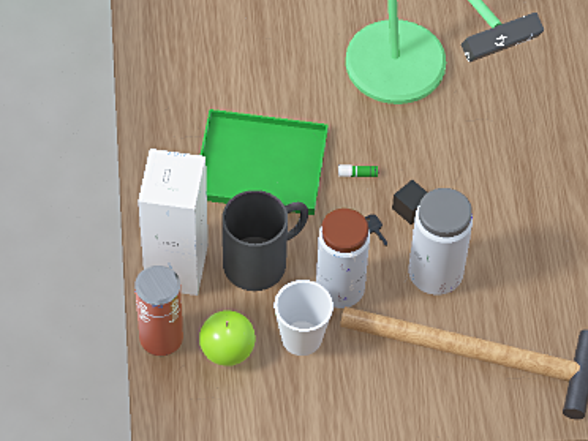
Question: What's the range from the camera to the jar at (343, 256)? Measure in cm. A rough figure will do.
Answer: 243 cm

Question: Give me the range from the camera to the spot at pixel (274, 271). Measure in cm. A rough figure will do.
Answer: 252 cm

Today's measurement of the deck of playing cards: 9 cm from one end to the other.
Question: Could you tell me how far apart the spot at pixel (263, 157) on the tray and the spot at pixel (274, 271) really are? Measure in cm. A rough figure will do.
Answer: 19 cm

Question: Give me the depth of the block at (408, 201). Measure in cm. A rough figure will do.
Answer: 258 cm

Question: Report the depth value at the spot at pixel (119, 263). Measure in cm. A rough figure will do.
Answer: 362 cm

